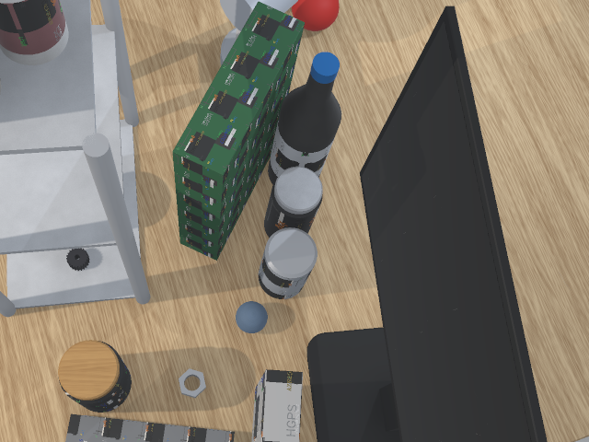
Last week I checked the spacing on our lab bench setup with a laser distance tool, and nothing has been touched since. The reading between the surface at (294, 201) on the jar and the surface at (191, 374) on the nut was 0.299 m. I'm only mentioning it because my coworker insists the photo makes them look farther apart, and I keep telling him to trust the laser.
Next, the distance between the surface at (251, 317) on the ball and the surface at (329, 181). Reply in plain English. Straight-line distance, the surface at (251, 317) on the ball to the surface at (329, 181): 0.279 m.
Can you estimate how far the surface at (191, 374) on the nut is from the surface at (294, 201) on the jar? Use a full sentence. As the crow flies, the surface at (294, 201) on the jar to the surface at (191, 374) on the nut is 0.299 m.
